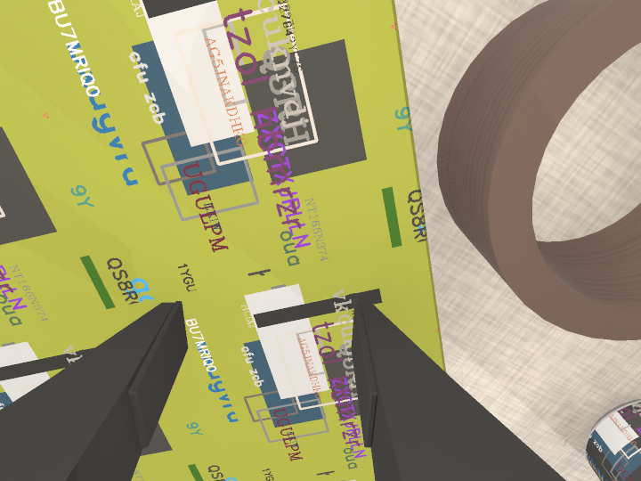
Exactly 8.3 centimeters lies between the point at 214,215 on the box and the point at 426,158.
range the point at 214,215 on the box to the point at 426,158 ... 8.3 centimeters
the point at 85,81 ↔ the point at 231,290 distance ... 5.9 centimeters
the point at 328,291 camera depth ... 11.3 centimeters
